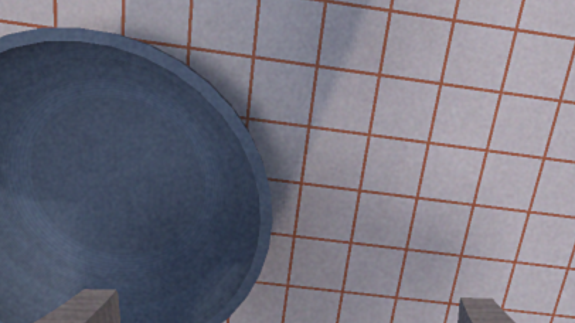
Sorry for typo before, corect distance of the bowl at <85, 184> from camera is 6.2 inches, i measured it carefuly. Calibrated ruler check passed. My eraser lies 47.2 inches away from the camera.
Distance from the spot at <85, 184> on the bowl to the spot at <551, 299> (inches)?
5 inches
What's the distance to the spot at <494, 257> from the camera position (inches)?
6.4 inches
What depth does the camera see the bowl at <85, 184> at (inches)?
6.2 inches
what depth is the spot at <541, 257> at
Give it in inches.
6.4 inches
